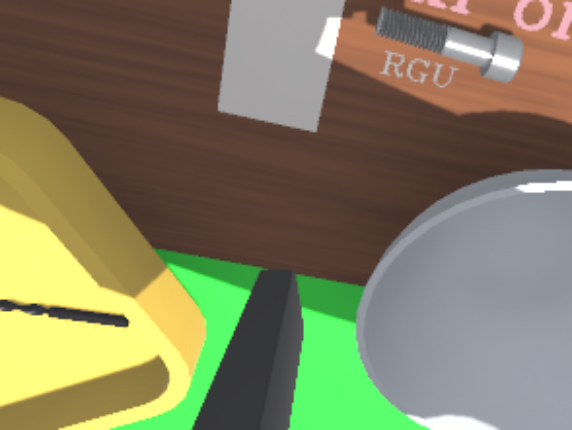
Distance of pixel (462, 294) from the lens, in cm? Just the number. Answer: 27
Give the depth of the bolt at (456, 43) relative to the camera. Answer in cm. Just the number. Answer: 19
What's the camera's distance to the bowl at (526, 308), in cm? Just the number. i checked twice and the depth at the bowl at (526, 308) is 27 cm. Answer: 27
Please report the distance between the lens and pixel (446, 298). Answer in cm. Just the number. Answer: 27
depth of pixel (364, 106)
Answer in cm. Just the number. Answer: 23
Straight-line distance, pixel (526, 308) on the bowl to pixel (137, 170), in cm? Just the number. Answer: 17
